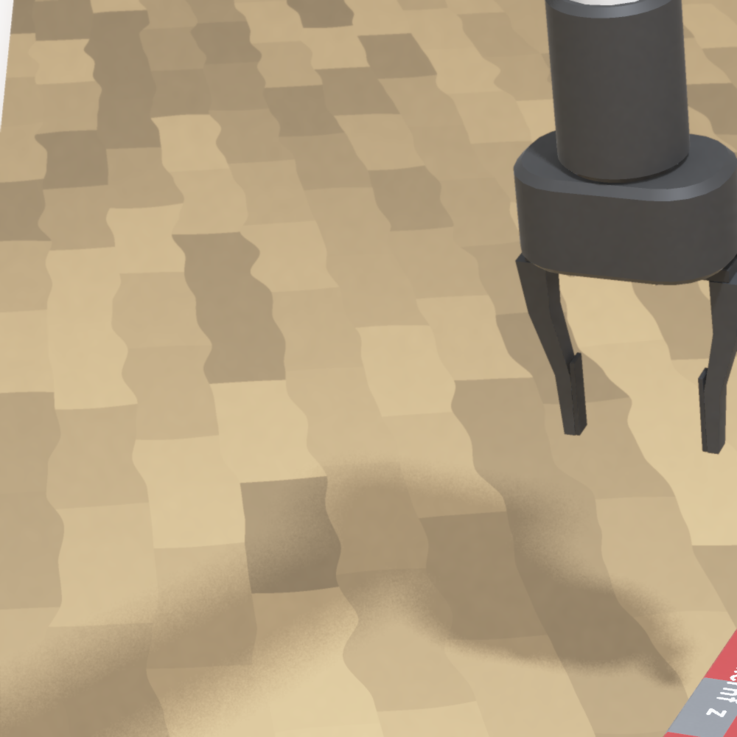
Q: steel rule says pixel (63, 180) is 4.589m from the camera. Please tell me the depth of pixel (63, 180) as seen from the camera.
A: 4.589m
